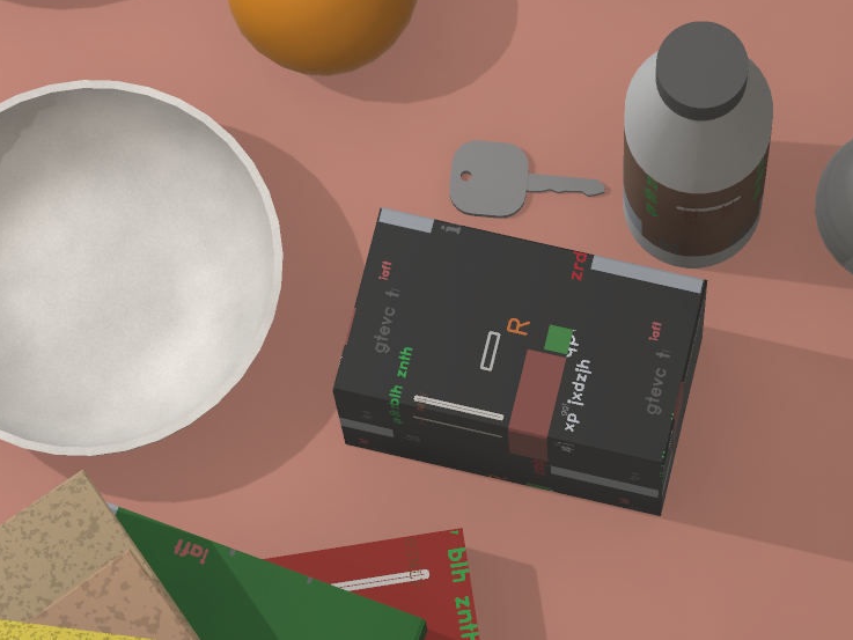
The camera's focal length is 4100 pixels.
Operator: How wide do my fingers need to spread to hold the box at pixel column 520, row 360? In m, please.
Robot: Probably around 0.12 metres.
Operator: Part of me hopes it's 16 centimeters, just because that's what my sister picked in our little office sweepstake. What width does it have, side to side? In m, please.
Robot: Somewhere near 0.12 metres.
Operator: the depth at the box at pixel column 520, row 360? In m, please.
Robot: It's 1.37 metres away.
